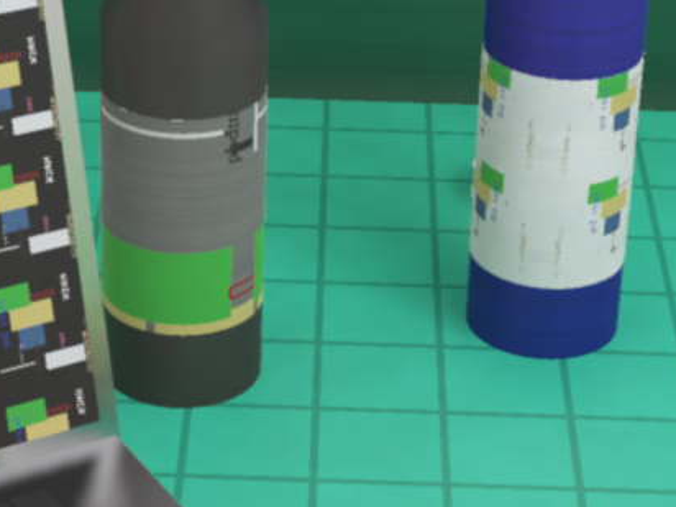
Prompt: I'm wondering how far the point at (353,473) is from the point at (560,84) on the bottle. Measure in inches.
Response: 8 inches

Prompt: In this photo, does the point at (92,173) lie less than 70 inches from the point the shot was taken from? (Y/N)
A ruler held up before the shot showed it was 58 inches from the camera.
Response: Y

